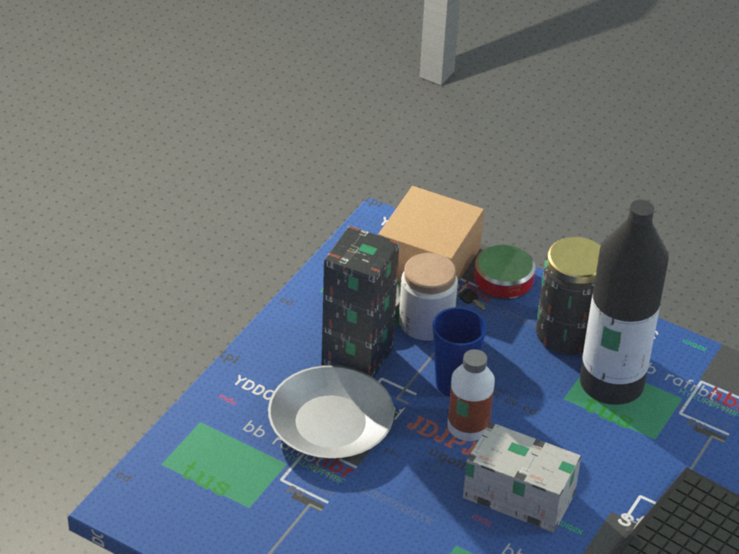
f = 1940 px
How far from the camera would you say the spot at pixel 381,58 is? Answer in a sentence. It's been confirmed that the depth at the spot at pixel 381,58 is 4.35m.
I'll go with the given 4.35m.
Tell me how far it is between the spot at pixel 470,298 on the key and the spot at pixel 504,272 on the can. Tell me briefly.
Straight line: 0.06m.
